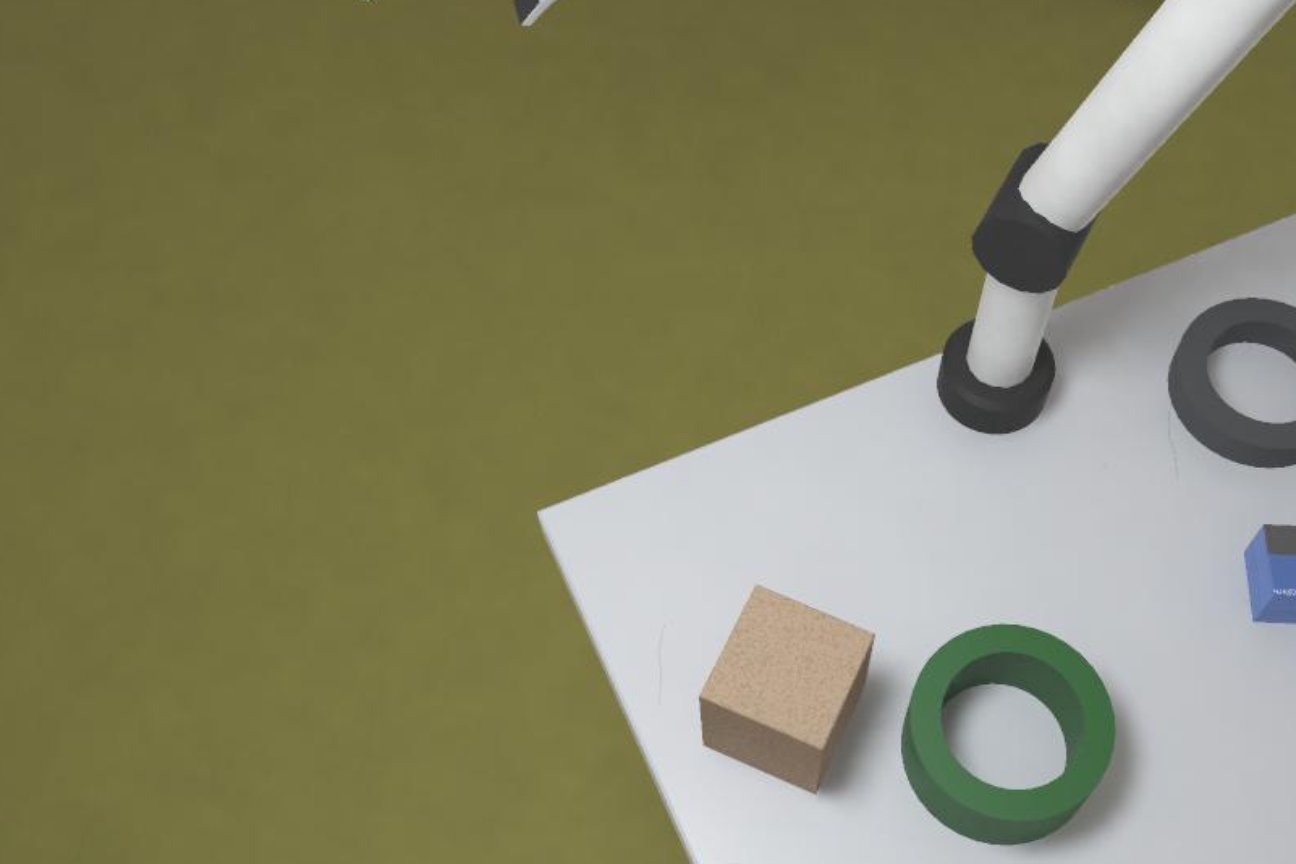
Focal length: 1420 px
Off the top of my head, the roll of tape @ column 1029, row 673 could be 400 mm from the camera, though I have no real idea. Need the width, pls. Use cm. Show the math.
Distance ≈ 74.4 cm
Endpoints: (919, 676), (1091, 791)
Apparent size = √((1091 − 919)² + (791 − 676)²) = 207 px
Real size = distance × apparent size ÷ focal length = 74.4 × 207 ÷ 1420 = 10.8 cm
